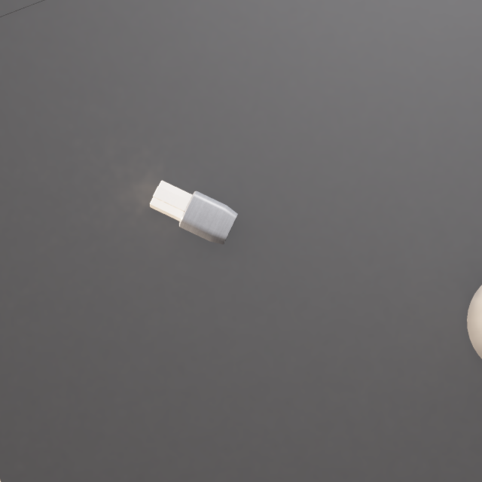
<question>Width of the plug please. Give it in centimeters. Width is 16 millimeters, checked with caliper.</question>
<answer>1.6 cm</answer>
